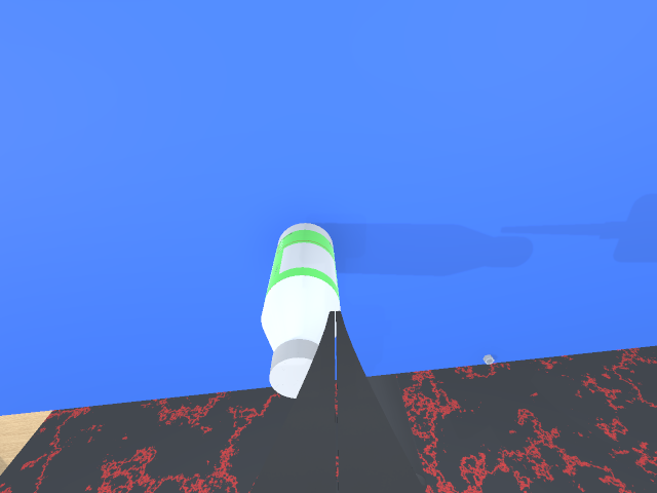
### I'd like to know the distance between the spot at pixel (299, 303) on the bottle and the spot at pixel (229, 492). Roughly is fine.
About 60 centimetres apart.

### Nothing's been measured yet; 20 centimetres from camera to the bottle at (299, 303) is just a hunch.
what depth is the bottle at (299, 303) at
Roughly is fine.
19 centimetres or so.

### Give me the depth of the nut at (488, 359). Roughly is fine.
Approximately 37 centimetres.

